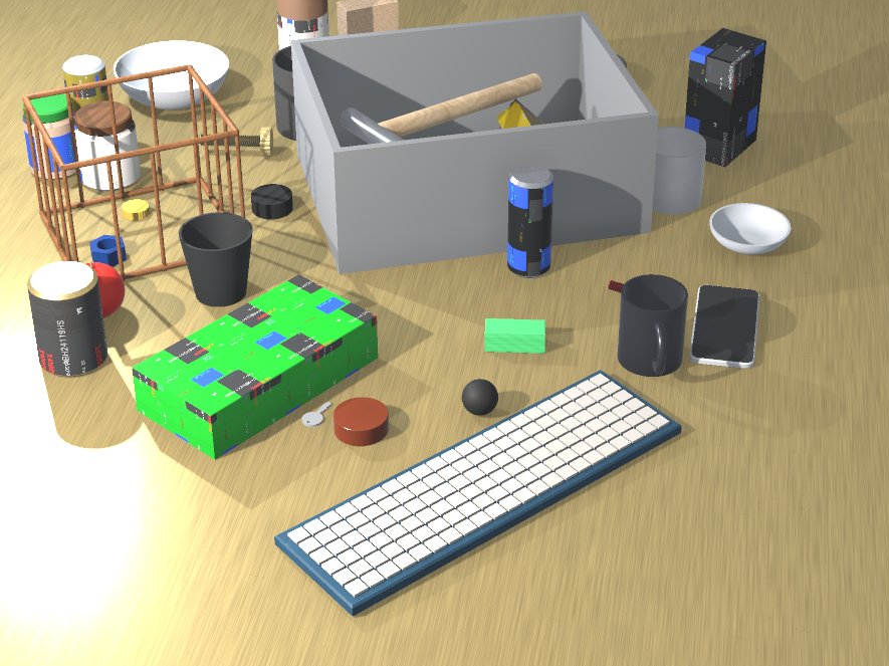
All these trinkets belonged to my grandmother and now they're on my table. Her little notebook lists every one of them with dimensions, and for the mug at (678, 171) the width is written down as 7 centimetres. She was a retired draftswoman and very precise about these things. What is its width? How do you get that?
Actual size = 7.0 cm (from the question)
No estimate is needed, so the answer is 7.0 cm.
